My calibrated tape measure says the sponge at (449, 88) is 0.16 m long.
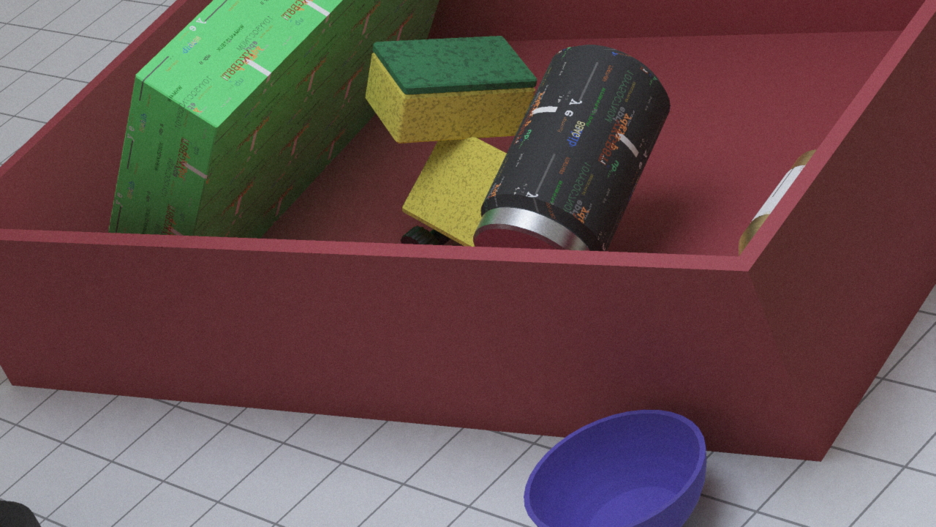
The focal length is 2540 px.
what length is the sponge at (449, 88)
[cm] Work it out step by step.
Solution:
Actual span ≈ 16.0 cm (your figure)
No estimate is needed, so the answer is 16.0 cm.
